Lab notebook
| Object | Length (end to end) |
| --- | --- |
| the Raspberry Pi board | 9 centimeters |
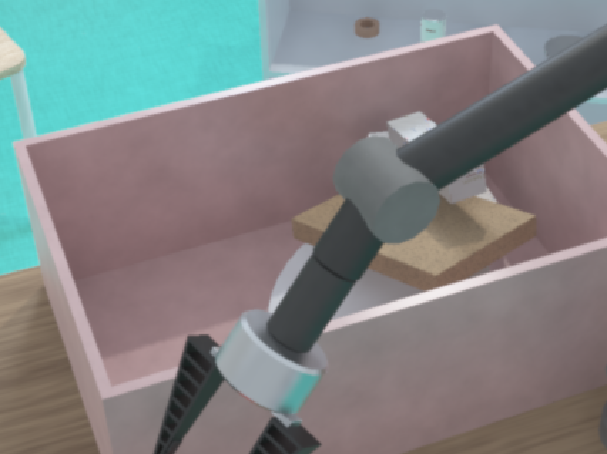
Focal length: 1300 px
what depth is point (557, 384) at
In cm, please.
141 centimeters
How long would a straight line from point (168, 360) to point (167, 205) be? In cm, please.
20 centimeters
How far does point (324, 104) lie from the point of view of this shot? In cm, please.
156 centimeters
